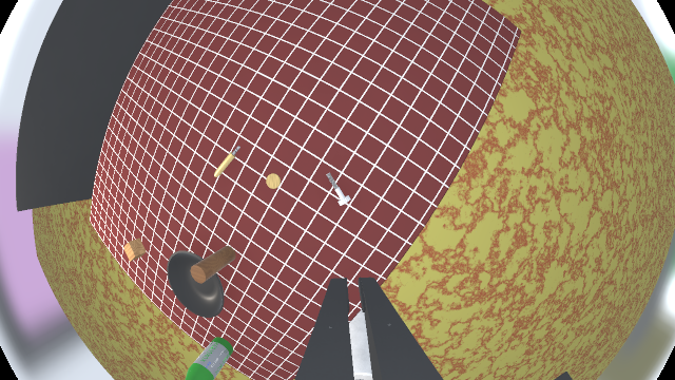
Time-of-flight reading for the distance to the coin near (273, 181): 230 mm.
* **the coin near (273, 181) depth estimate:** 230 mm
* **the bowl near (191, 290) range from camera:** 251 mm
